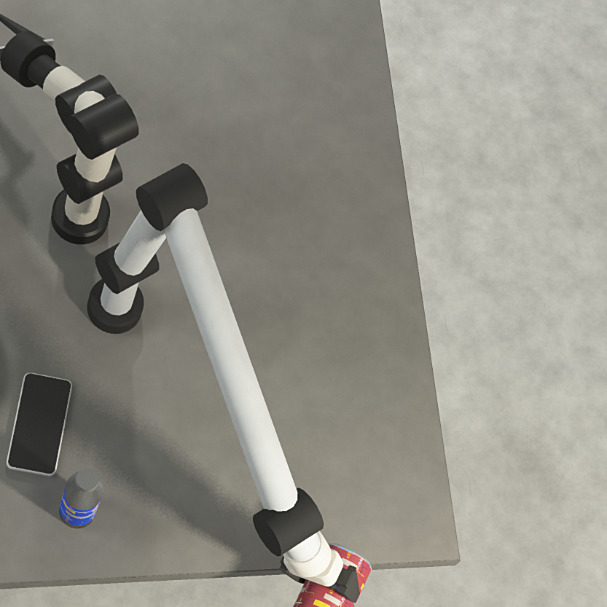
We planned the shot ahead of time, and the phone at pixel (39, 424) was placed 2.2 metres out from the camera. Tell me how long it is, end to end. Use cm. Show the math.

Distance = 220.0 cm, as given
Opposite edges: (30, 472), (48, 376)
Apparent size = sqrt((48 - 30)^2 + (472 - 376)^2) = 98 px
Focal length: about 1880 px
Real size = distance * apparent size / focal length = 220.0 * 98 / 1880 = 11.5 cm
